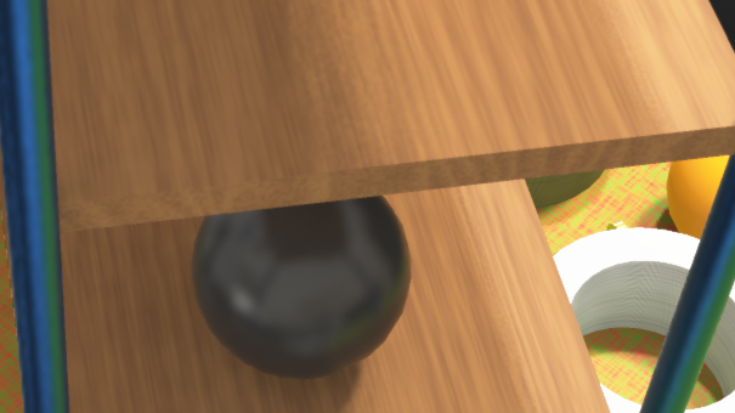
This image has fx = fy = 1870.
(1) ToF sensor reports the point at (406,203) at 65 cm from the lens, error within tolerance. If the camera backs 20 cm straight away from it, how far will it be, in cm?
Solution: That would be 85 cm.
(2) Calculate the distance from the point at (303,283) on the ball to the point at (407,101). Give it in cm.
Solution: I get 11 cm.
